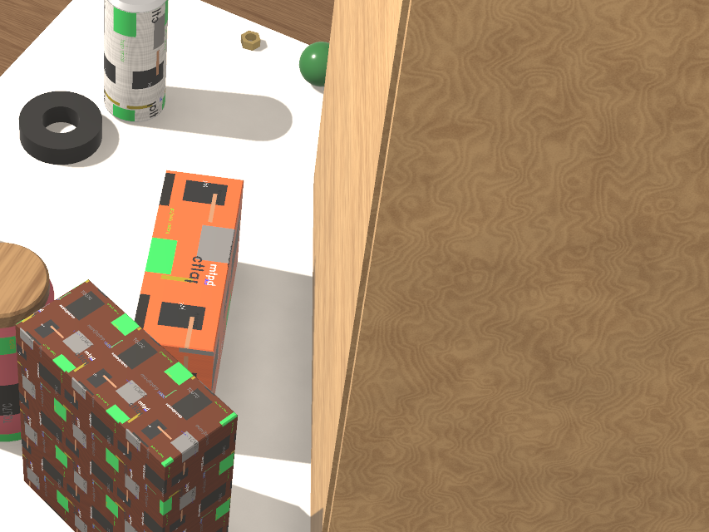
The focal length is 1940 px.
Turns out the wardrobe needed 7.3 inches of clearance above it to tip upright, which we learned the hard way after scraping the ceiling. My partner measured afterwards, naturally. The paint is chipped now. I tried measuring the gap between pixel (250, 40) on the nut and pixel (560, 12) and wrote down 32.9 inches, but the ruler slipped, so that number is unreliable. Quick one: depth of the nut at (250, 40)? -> The camera is 69.5 inches from the nut at (250, 40).
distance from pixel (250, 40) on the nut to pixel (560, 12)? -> Roughly 33.4 inches.
